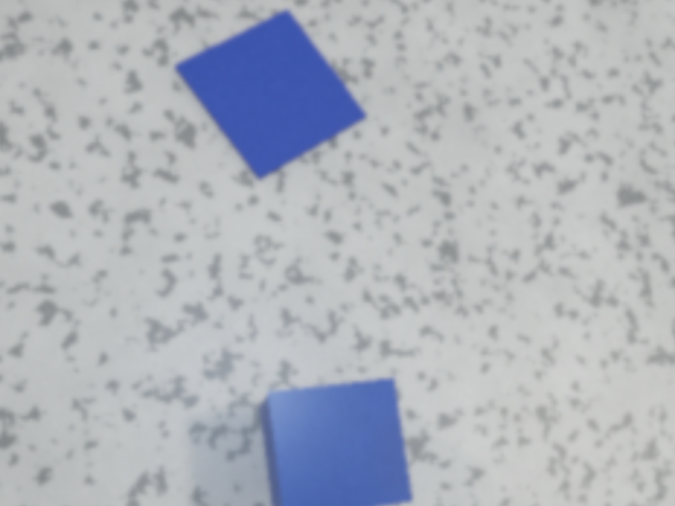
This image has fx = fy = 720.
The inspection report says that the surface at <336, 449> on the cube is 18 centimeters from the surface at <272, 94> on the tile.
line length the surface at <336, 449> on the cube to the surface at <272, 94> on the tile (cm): 18
